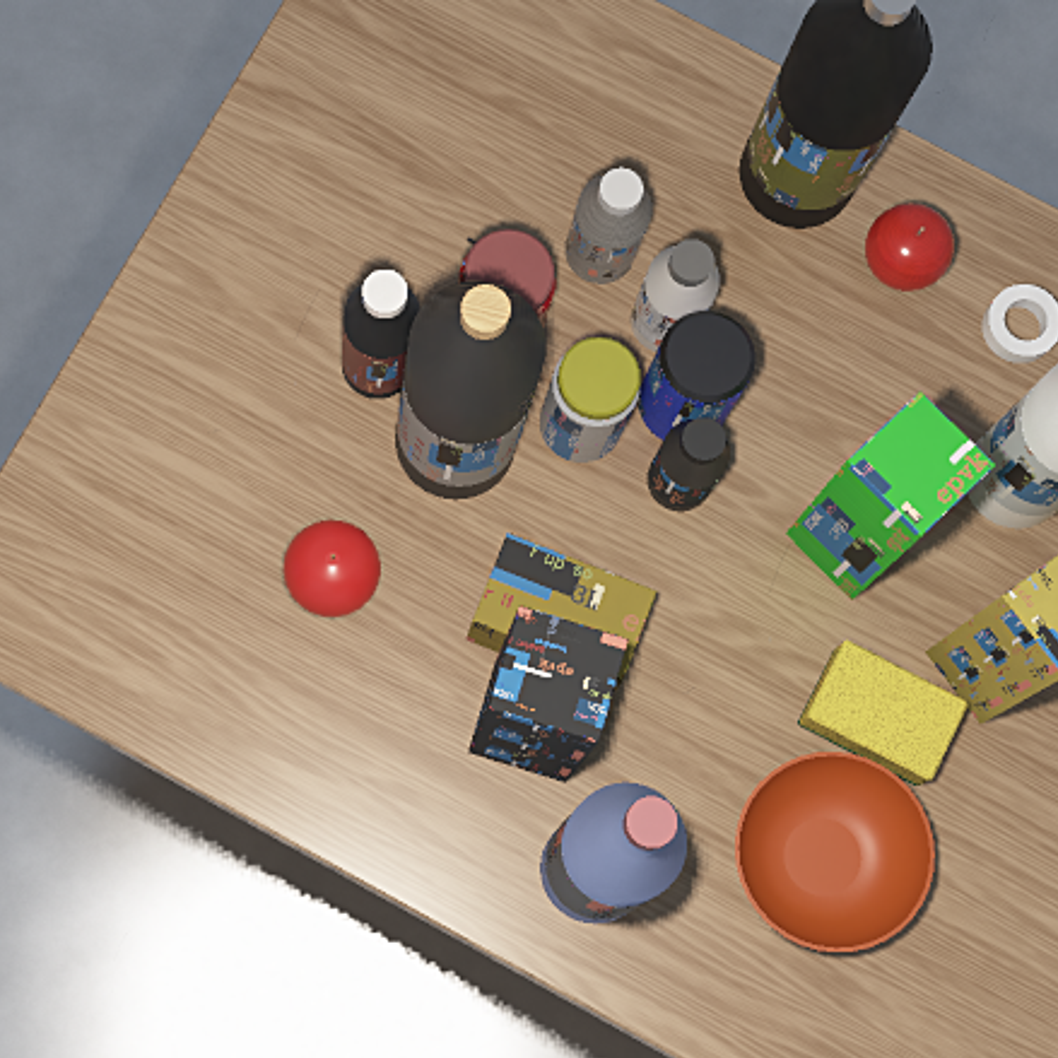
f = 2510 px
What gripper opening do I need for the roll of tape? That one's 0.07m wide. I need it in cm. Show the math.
Physical size = 7.0 cm (your figure)
No estimate is needed, so the answer is 7.0 cm.
